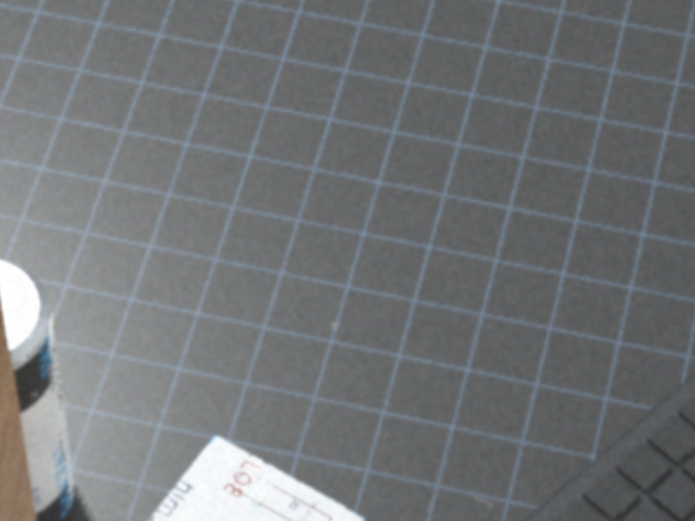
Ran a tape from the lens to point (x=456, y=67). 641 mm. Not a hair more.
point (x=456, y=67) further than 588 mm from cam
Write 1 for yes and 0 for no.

1

